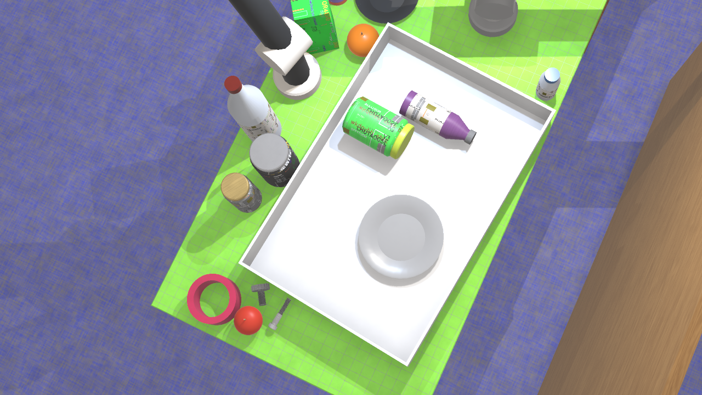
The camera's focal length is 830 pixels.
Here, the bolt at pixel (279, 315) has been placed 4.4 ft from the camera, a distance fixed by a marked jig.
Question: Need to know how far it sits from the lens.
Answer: 4.4 ft.

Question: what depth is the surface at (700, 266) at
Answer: 3.2 ft.

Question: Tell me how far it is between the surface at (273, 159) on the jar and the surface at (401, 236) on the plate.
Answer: 0.8 ft.

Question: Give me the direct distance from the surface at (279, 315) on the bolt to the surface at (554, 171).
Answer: 3.1 ft.

